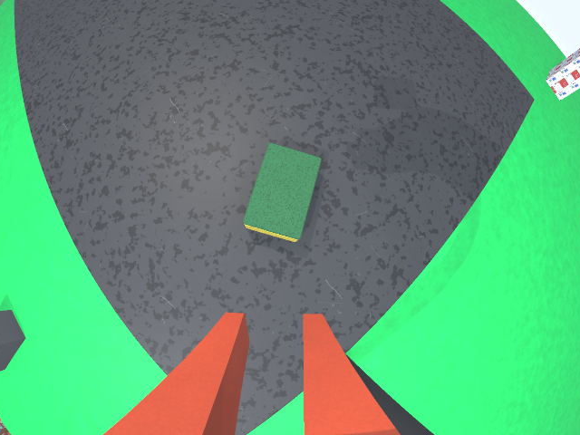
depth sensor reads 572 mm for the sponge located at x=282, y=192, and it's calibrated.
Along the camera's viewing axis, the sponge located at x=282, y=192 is 572 mm out.
